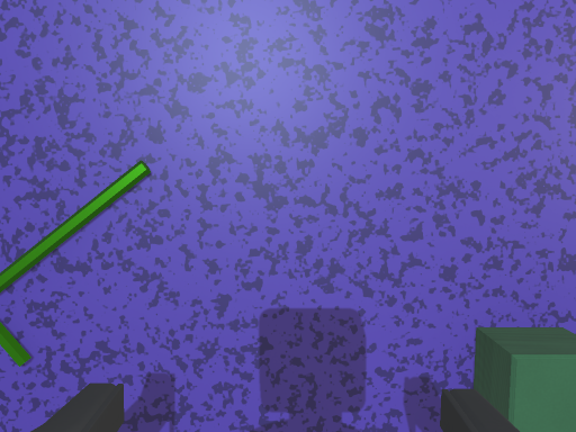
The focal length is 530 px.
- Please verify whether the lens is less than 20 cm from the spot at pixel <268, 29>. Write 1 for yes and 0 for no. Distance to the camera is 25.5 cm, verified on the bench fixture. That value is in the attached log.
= 0
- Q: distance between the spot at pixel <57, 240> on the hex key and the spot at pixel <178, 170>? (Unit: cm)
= 6.6
